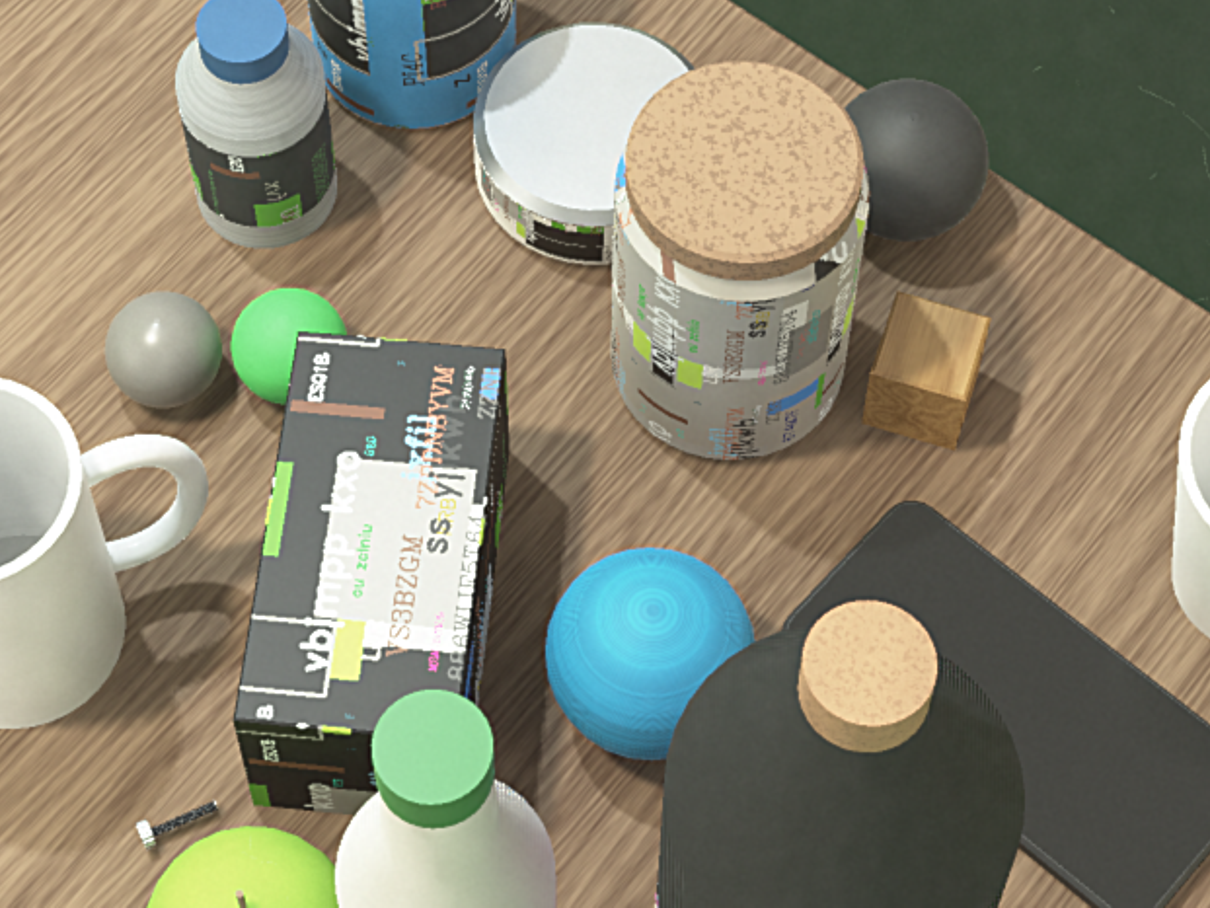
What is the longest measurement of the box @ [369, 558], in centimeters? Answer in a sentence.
The overall length of the box @ [369, 558] works out to 15.1 cm.
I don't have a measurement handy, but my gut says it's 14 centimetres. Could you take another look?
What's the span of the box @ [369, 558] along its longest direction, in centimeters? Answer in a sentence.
The span of the box @ [369, 558] along its longest direction is 15.1 cm.
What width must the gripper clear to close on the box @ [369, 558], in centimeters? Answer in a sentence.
The width of the box @ [369, 558] is 7.4 cm.
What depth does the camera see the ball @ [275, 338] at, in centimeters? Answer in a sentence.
The camera is separated from the ball @ [275, 338] by 106.3 cm.
